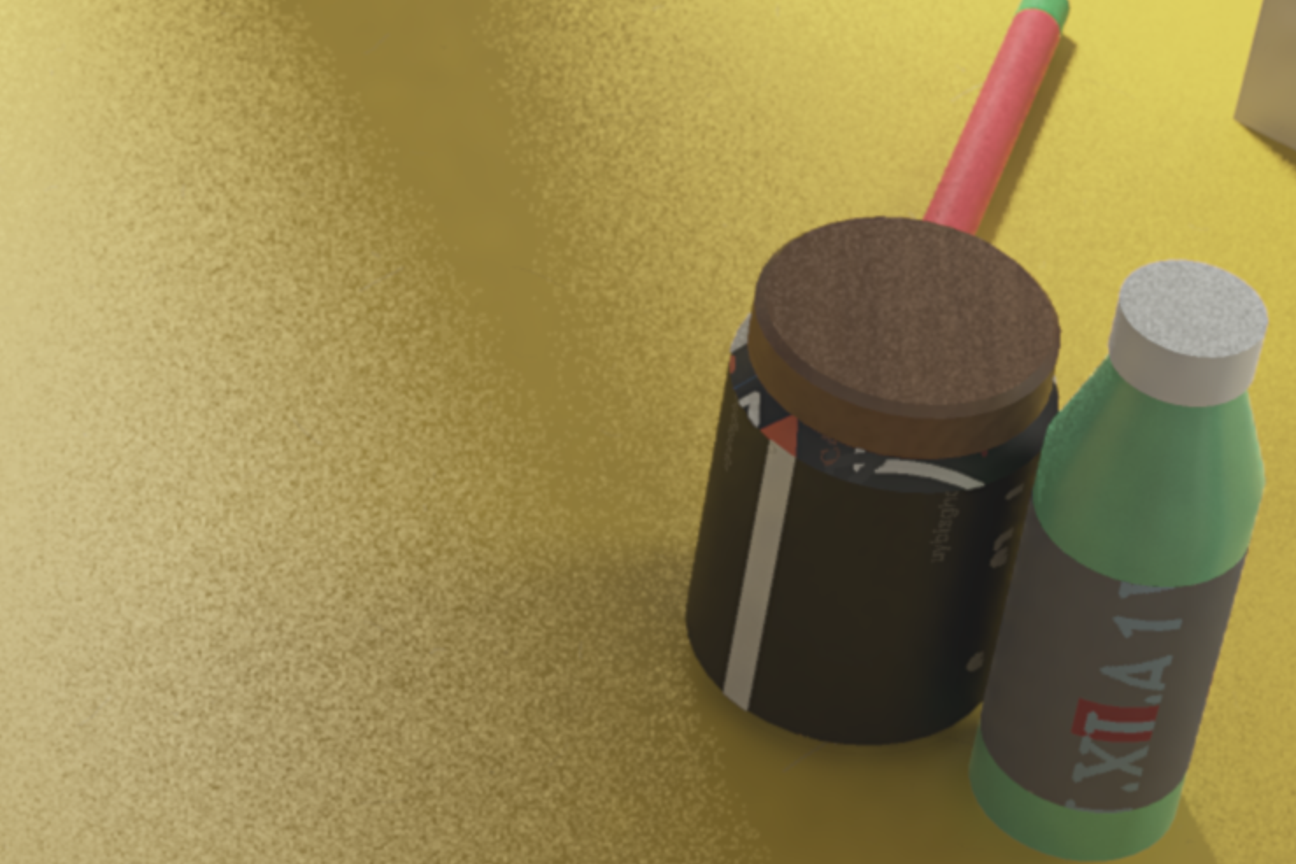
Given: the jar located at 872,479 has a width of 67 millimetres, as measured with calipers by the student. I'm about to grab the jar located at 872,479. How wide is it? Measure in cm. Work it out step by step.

Real size = 6.7 cm (as stated)
There's nothing to calculate: the width is 6.7 cm.
